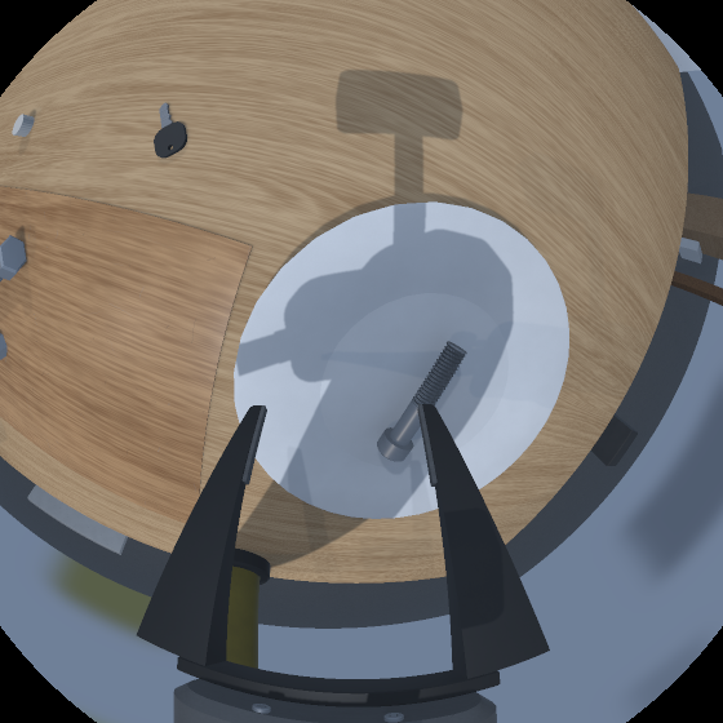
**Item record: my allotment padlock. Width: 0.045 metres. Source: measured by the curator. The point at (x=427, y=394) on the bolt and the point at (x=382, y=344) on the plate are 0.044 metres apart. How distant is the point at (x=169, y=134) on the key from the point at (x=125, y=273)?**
0.093 metres.

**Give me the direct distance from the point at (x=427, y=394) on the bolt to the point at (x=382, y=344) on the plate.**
0.044 metres.

